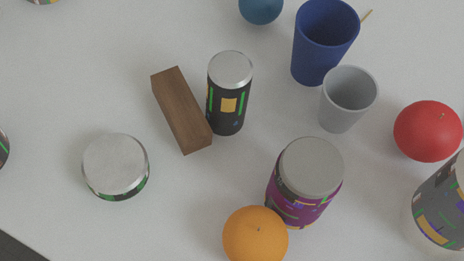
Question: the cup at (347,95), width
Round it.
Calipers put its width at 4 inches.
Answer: 4 inches.

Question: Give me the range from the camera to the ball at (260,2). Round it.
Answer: About 33 inches.

